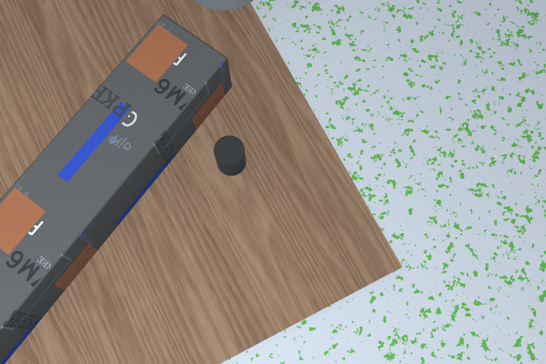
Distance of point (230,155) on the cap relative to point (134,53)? That's roughly 0.075 m.
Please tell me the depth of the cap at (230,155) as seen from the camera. 0.356 m or so.
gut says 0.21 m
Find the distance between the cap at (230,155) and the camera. It's roughly 0.356 m from the lens.
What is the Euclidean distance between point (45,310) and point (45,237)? About 0.048 m.
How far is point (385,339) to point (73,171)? I get 0.185 m.
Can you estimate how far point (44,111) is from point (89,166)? I'd say 0.072 m.
